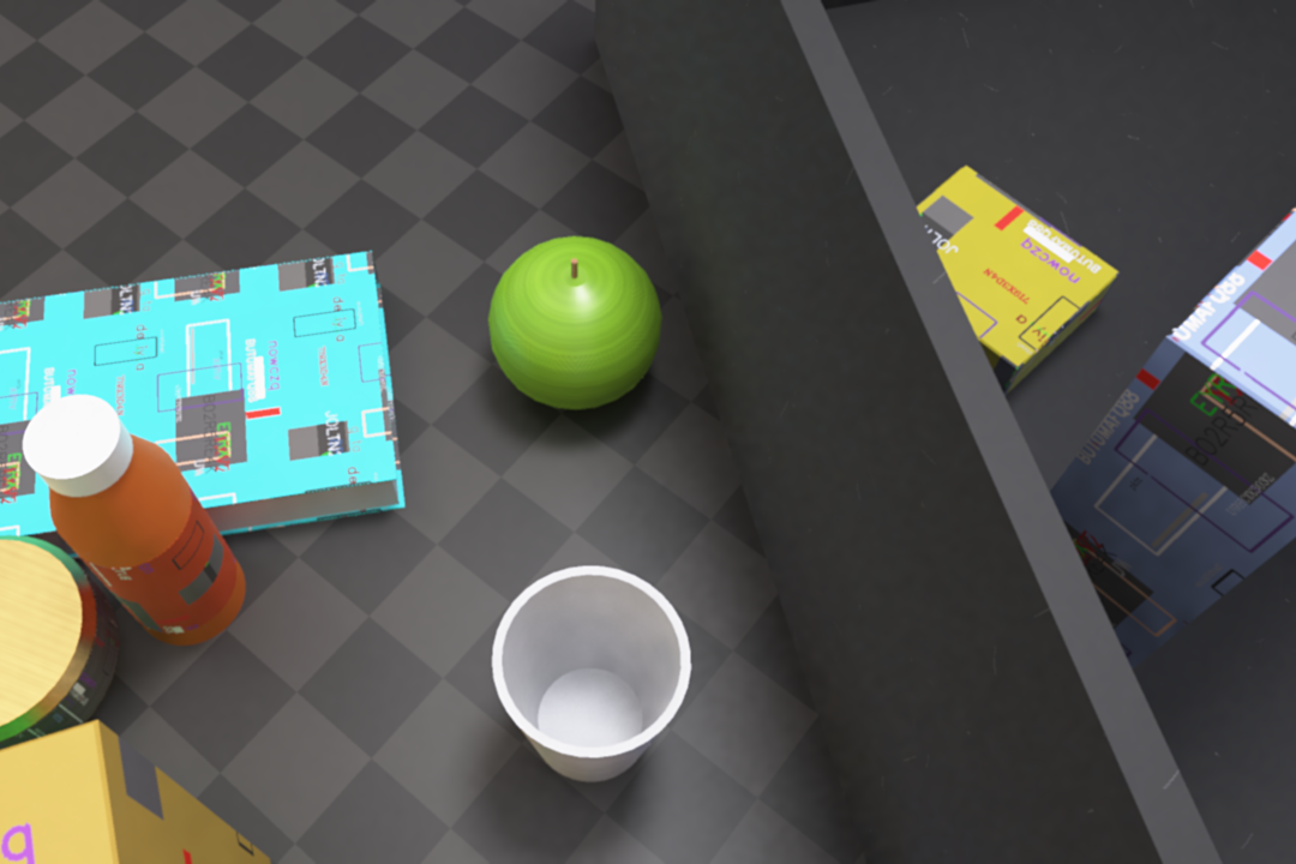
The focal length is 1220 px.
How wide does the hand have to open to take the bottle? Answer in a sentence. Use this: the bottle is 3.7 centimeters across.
The width across the bottle works out to 3.7 centimeters.

